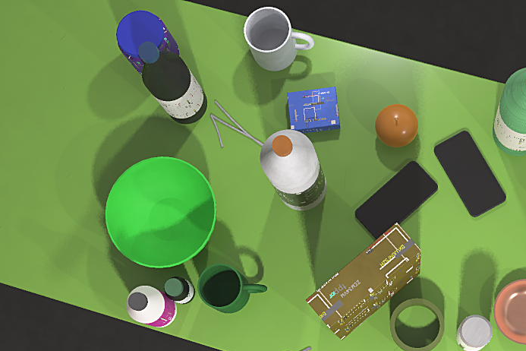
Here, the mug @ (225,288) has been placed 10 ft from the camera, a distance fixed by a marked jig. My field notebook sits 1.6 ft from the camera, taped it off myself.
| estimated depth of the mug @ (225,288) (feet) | 10 |
